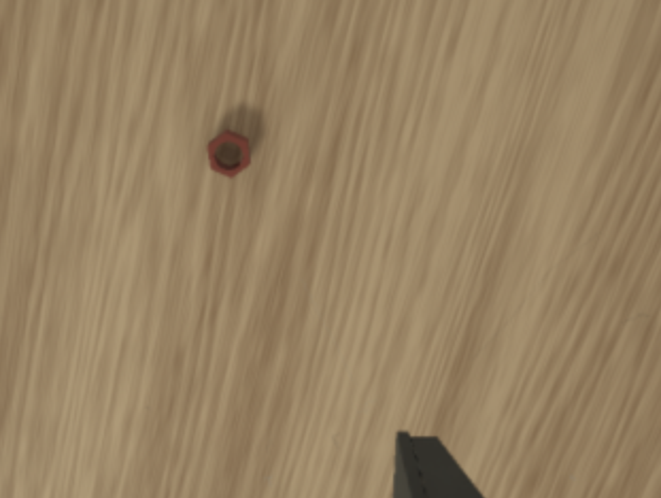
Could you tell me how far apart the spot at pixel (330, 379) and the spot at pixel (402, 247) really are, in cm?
4.1 centimetres
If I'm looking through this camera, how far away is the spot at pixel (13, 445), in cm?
24.4 centimetres
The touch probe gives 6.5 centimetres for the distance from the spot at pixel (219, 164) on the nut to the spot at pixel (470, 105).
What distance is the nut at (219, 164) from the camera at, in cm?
22.8 centimetres
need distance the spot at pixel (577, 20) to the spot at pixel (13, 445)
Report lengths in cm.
19.2 centimetres
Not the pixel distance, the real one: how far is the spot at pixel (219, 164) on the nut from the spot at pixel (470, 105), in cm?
6.5 centimetres
